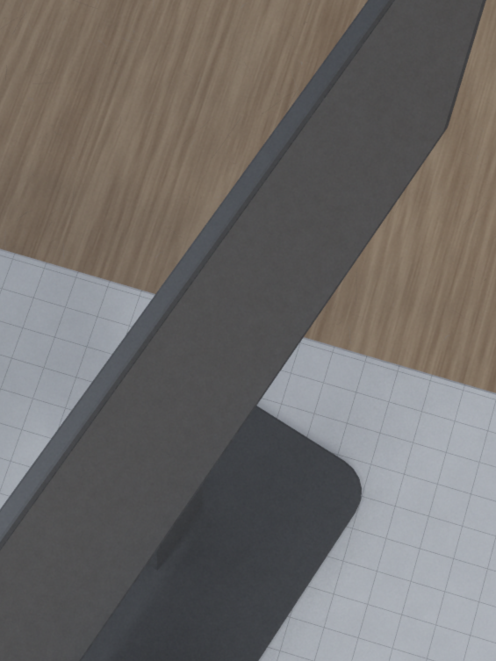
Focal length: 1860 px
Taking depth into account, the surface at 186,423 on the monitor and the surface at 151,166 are 112 cm apart.
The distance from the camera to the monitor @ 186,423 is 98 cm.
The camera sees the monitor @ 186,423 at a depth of 98 cm.
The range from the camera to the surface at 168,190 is 206 cm.
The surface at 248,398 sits 112 cm from the camera.
